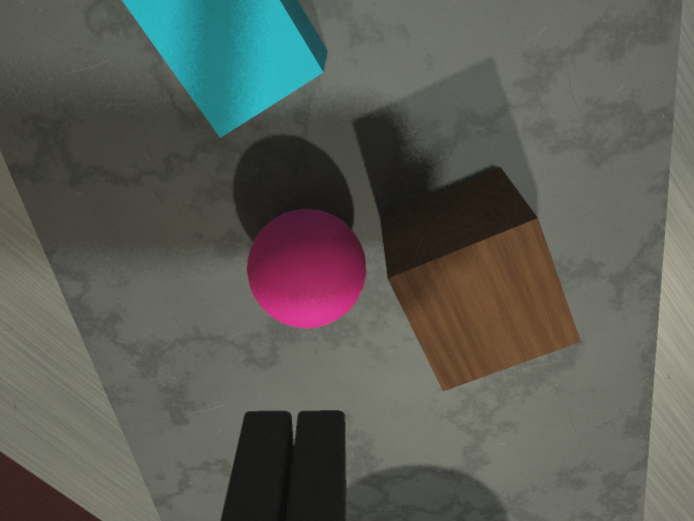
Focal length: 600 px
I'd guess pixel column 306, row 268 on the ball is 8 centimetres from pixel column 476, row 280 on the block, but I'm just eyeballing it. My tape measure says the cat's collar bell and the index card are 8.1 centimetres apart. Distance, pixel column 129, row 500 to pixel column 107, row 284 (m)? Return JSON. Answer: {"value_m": 0.123}
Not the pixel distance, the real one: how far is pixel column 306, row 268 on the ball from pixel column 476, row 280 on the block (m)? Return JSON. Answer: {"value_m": 0.055}
